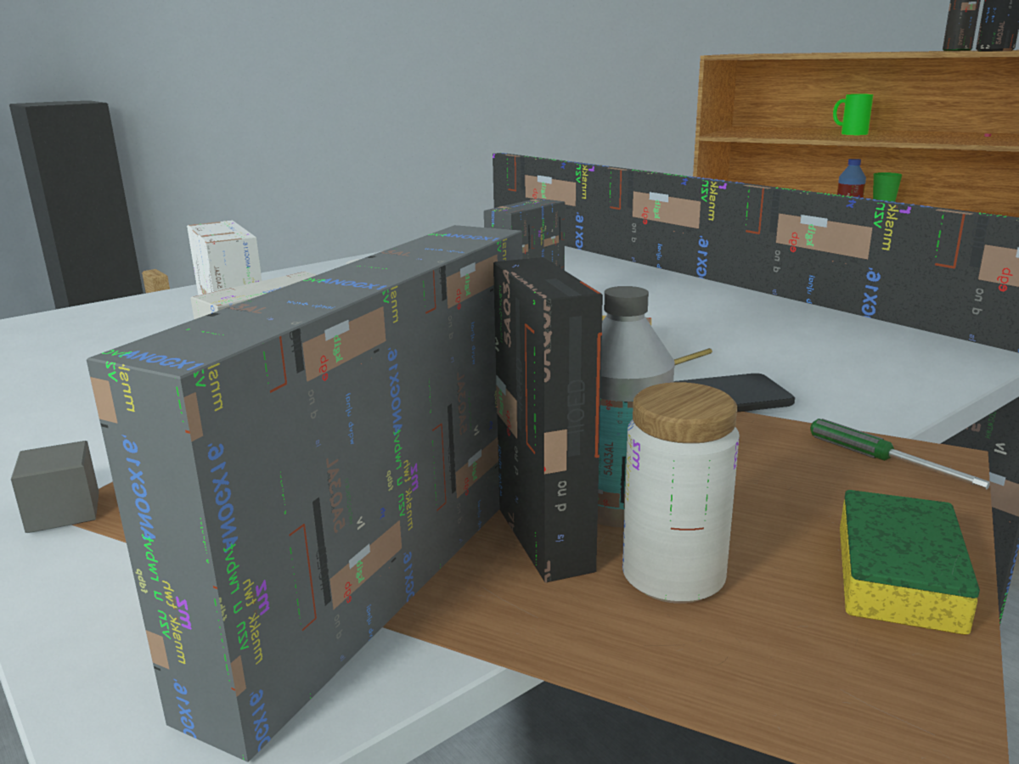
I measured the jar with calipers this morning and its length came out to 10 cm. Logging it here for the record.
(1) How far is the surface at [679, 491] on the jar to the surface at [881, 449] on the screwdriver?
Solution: 21.3 cm
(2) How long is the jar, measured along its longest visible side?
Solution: 10 cm
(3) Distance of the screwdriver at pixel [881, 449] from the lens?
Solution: 51 cm
